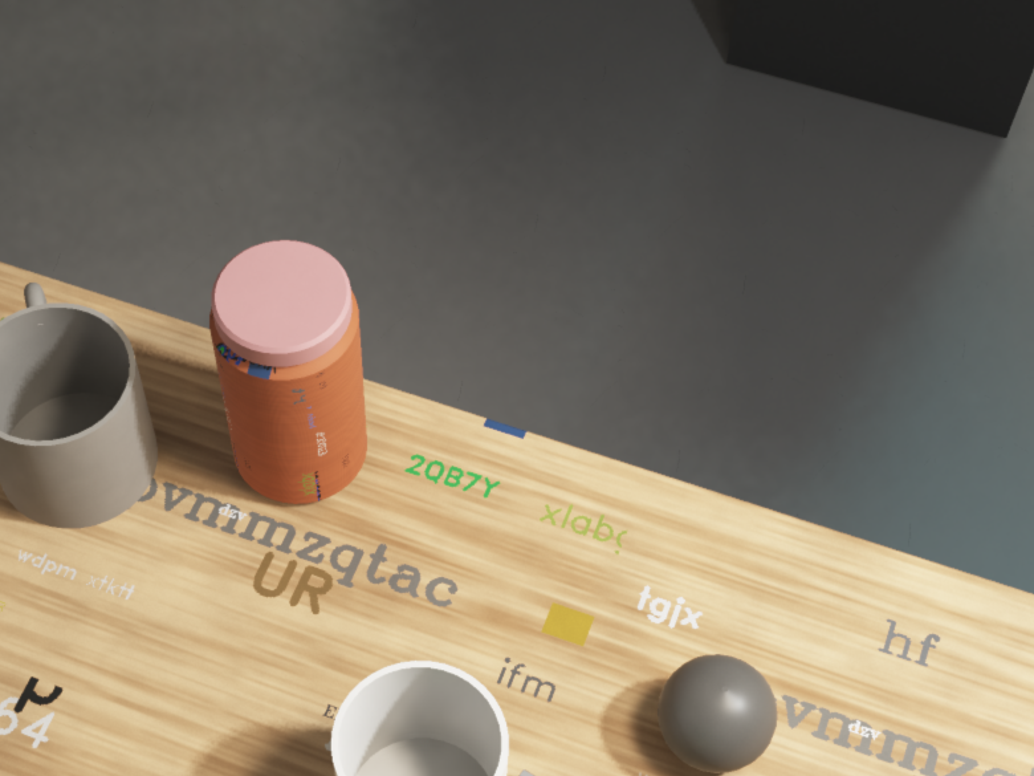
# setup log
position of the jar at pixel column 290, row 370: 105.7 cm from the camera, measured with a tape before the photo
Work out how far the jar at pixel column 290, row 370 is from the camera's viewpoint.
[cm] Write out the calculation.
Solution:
Depth = 105.7 cm (from the question)
So the depth is 105.7 cm.
